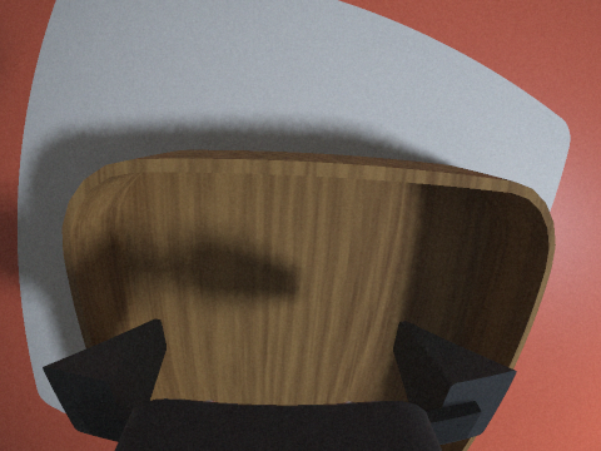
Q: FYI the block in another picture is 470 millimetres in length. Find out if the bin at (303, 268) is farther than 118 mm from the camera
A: Yes
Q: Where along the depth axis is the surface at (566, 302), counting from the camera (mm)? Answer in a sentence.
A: Measured from the camera, the surface at (566, 302) is 185 mm away.
